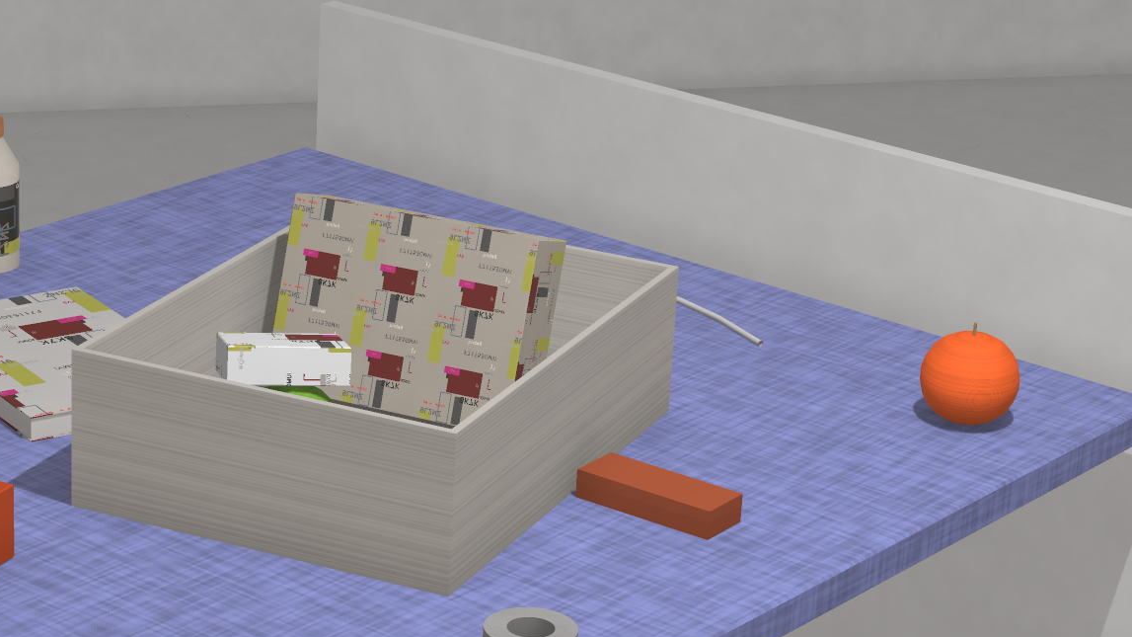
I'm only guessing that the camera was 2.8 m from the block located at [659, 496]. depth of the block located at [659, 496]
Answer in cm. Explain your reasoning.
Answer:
True span ≈ 12.5 cm
Endpoints: (577, 470), (739, 521)
Span in pixels = √((739 - 577)² + (521 - 470)²) = 170 px
Focal length ≈ 3290 px
Depth = focal length × true span / span in pixels = 3290 × 12.5 / 170 = 241.9 cm
